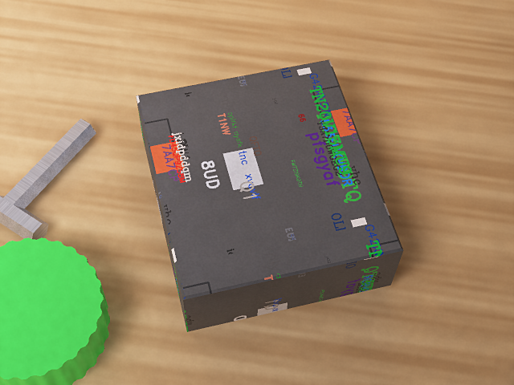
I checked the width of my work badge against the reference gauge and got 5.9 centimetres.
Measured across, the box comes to 7.5 centimetres.
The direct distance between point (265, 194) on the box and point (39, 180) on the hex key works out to 8.8 centimetres.
